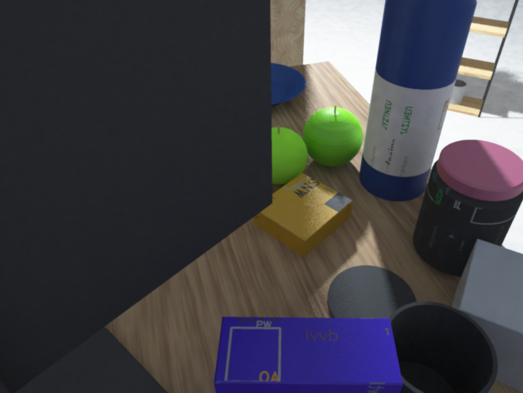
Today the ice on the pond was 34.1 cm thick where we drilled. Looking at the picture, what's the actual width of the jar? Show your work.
Depth ≈ 44.4 cm
Edges: (426, 187), (510, 227)
Size in pixels = √((510 − 426)² + (227 − 187)²) = 93 px
Focal length ≈ 460 px
Actual size = depth × size in pixels / focal length = 44.4 × 93 / 460 = 9.0 cm
